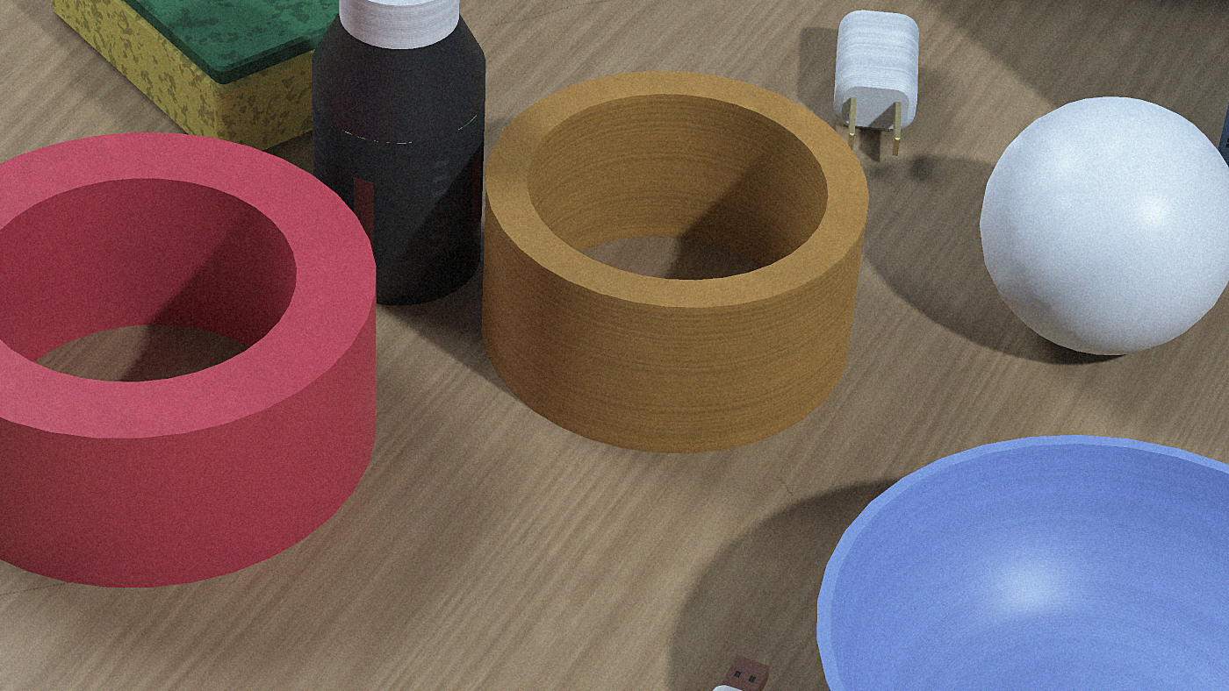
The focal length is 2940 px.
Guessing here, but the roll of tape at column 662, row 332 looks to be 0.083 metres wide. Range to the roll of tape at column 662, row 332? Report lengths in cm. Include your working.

Actual size ≈ 9.4 cm
Edge pixels: (483, 256), (859, 267)
Size in the image = √((859 − 483)² + (267 − 256)²) = 376 px
Depth = focal length × actual size / size in the image = 2940 × 9.4 / 376 = 73.5 cm
